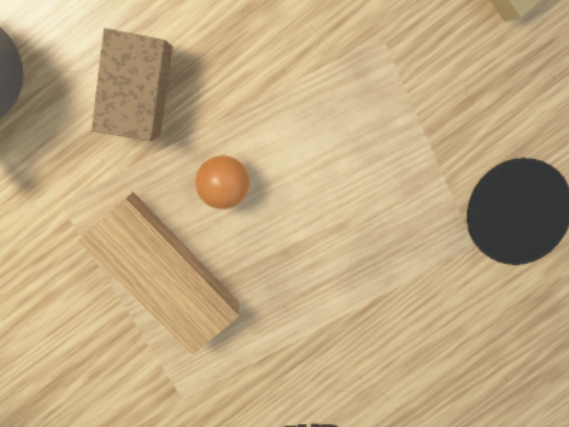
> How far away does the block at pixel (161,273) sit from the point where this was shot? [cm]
40.7 cm
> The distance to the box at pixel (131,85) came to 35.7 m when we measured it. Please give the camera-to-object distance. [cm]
That 35.7 m doesn't fit this picture. I'd estimate 35.7 cm.
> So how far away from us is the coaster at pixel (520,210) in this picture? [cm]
45.5 cm
